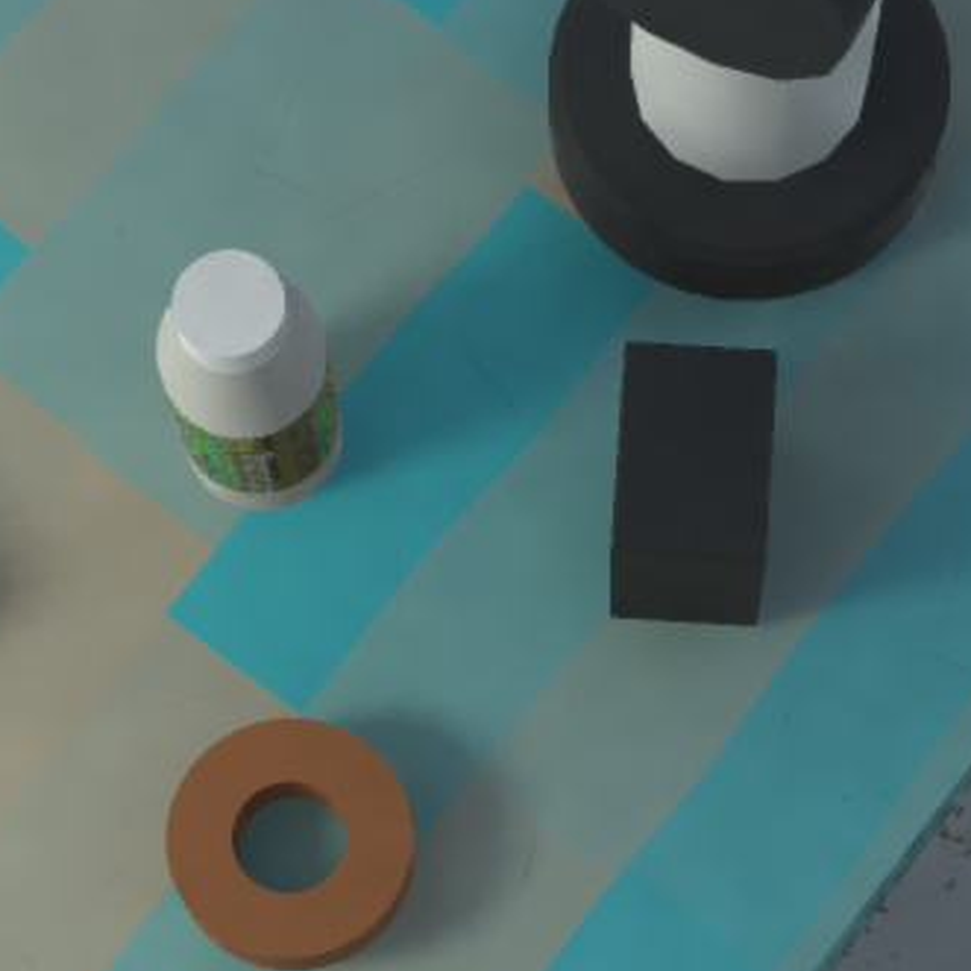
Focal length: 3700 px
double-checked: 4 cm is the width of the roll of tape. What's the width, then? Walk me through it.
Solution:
True size = 4.0 cm (as stated)
So the width is 4.0 cm.
